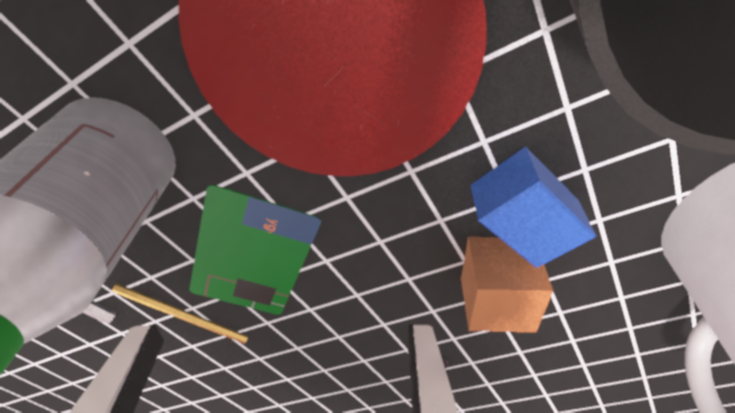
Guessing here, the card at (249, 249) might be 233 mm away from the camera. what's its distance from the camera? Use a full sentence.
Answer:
The camera is separated from the card at (249, 249) by 218 mm.
